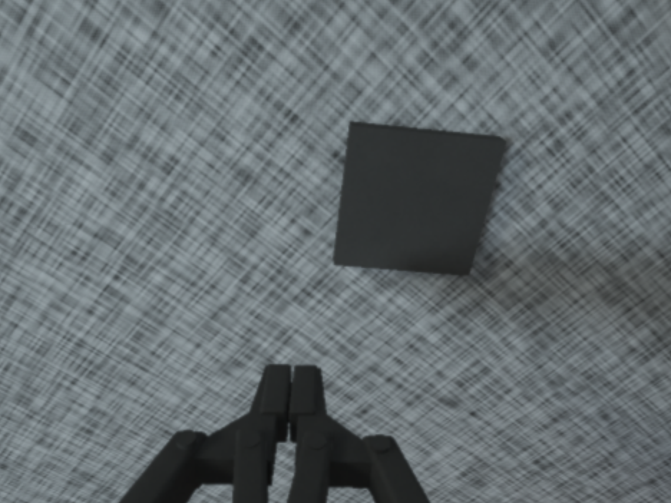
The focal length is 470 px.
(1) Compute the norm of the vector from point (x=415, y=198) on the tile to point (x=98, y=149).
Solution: 12.6 centimetres
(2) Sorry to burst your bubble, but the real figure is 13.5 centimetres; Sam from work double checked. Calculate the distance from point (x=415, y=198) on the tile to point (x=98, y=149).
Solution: 13.5 centimetres
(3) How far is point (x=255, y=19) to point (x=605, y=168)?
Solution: 15.9 centimetres
